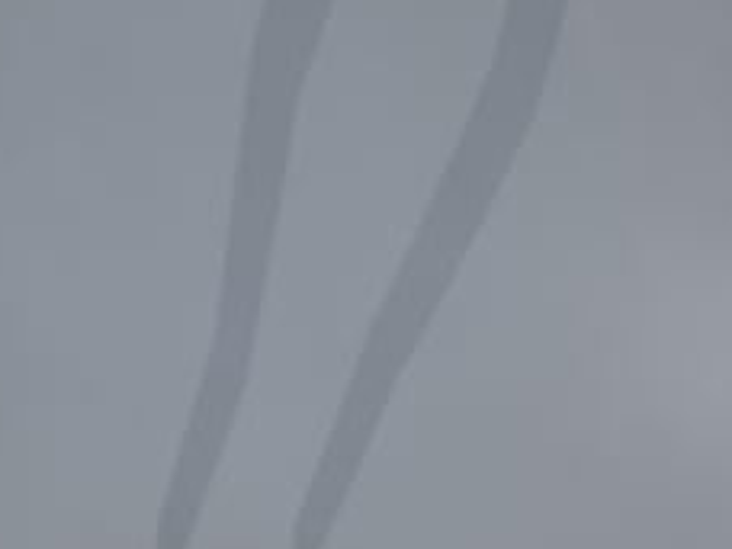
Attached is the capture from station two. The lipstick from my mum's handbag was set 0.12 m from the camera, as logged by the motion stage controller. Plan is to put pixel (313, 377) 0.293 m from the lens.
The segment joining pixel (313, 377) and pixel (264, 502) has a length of 0.031 m.
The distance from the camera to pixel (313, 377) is 0.143 m.
